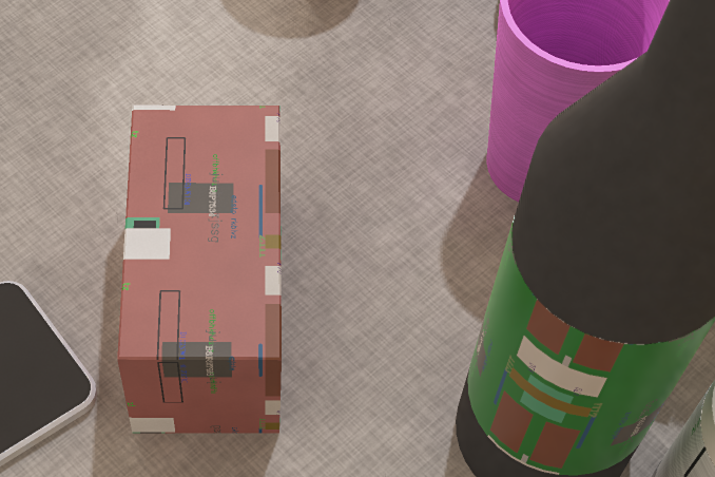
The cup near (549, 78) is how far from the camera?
22 inches
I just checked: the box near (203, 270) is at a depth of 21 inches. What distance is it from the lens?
21 inches
